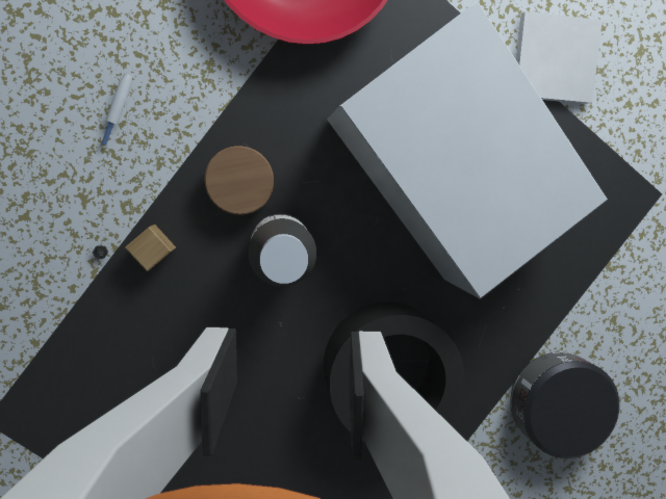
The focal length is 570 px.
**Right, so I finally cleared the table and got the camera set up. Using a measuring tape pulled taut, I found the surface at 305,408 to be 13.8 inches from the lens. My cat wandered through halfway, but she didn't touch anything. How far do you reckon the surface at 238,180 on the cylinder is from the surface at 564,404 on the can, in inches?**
9.1 inches.

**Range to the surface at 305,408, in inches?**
13.8 inches.

